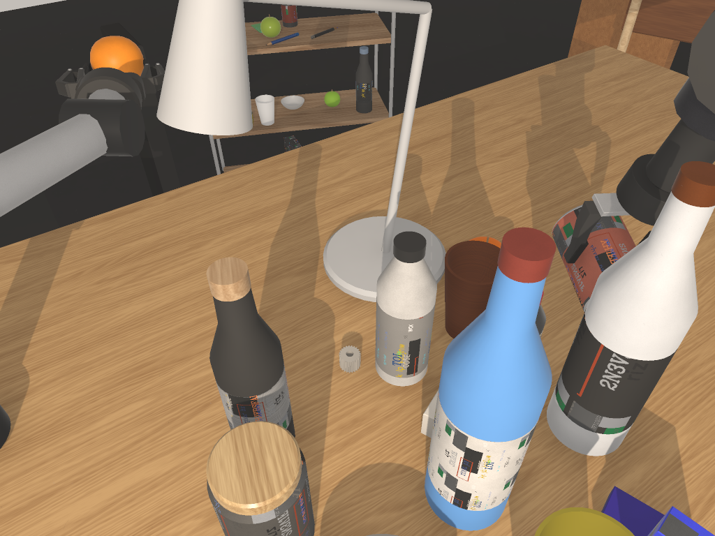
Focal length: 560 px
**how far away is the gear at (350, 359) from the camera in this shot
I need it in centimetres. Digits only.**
61.3

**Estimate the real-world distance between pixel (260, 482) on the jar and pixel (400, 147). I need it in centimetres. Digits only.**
41.5

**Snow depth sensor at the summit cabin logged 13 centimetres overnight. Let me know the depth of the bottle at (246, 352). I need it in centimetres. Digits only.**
44

